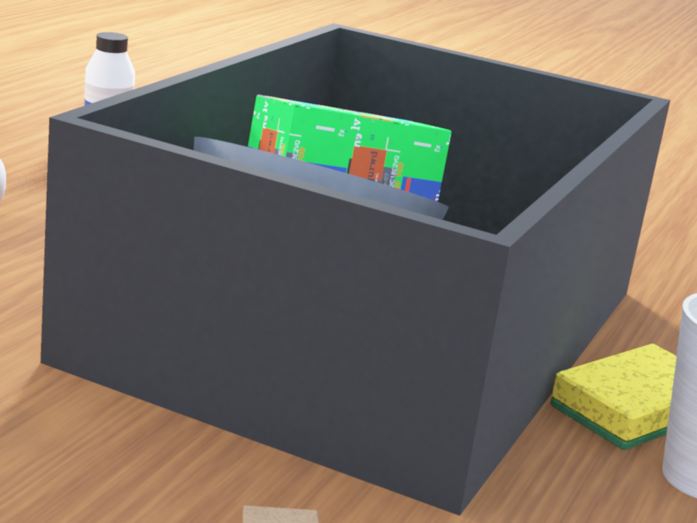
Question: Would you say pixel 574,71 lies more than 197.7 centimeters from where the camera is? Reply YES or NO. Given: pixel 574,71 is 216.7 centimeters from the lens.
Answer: YES

